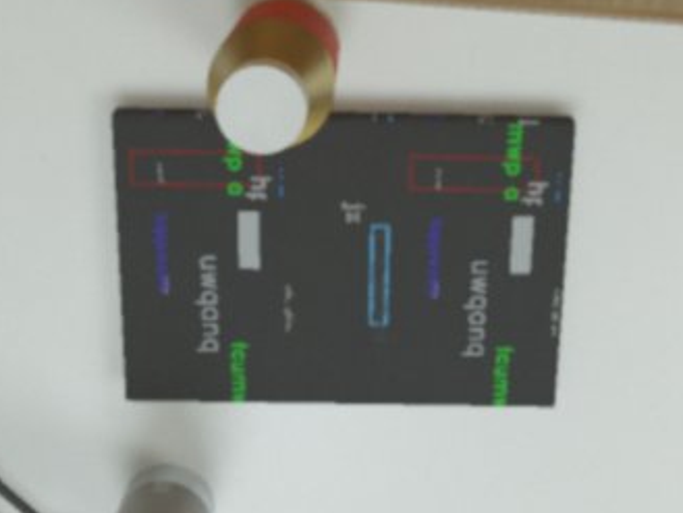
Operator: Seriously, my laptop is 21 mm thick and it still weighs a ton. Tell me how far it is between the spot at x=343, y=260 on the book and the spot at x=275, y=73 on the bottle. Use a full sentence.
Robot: The direct distance between the spot at x=343, y=260 on the book and the spot at x=275, y=73 on the bottle works out to 151 mm.
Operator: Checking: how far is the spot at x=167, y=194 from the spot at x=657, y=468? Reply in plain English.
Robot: Straight-line distance, the spot at x=167, y=194 to the spot at x=657, y=468: 271 mm.
